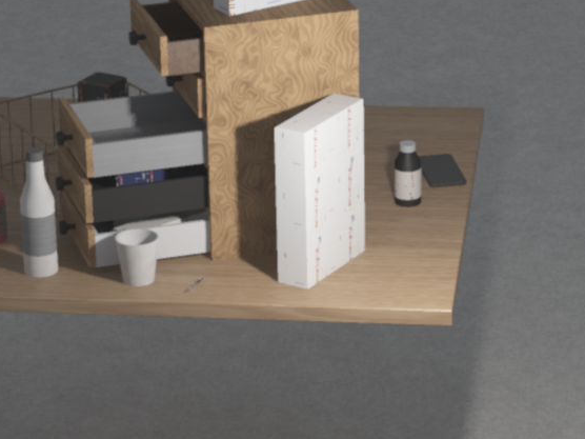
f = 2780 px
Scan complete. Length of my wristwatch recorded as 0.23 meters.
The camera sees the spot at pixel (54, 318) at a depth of 6.36 meters.
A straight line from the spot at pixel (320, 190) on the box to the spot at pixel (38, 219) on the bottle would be 0.5 meters long.
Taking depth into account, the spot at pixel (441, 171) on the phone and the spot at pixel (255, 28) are 0.66 meters apart.
